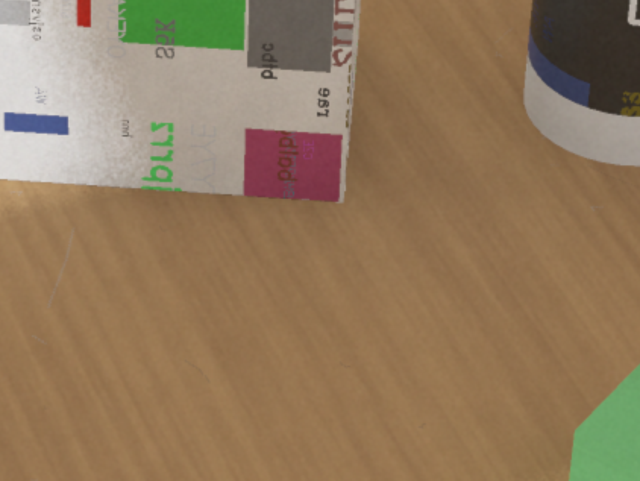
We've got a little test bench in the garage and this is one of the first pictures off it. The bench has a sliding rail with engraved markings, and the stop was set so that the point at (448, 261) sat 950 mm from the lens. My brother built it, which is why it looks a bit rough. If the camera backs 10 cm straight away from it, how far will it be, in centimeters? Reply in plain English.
It works out to 105 cm.
